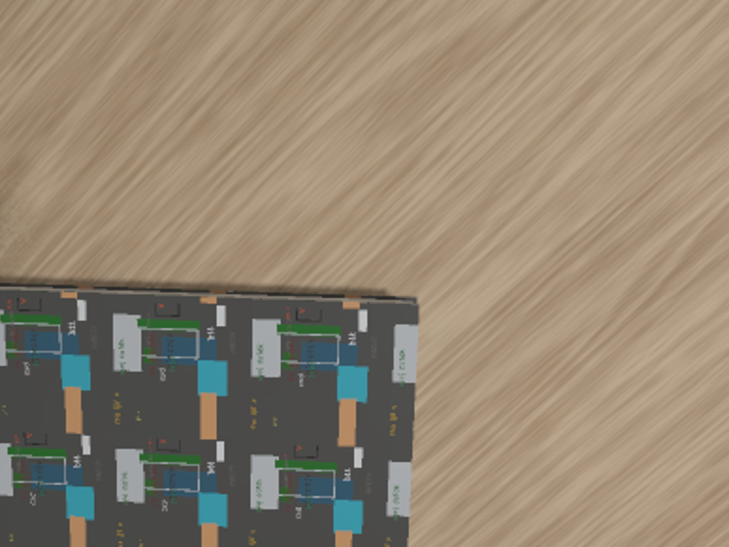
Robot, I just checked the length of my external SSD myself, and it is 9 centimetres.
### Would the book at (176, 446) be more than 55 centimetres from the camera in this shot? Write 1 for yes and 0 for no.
0

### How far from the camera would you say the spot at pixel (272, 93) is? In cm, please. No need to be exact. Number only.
35

